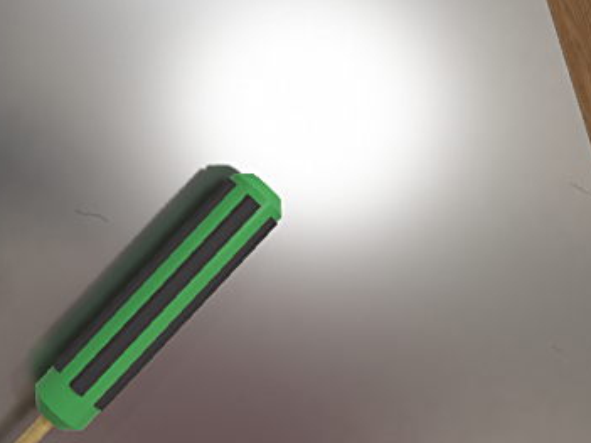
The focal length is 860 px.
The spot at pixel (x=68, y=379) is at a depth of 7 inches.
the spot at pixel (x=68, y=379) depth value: 7 inches
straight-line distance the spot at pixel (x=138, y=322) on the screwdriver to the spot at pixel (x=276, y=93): 2 inches
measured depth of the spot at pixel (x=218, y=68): 7 inches
